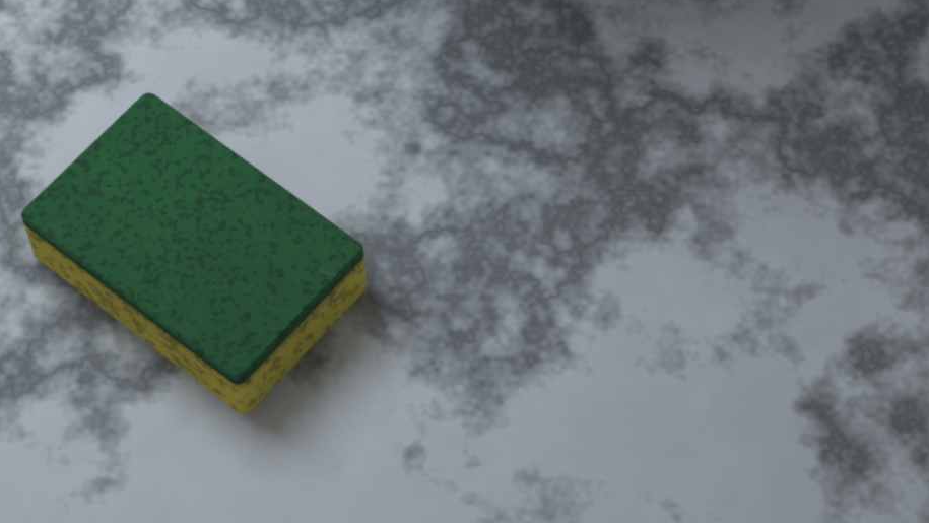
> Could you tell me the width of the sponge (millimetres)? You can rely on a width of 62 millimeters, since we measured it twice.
62 millimeters
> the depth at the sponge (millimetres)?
roughly 731 millimeters
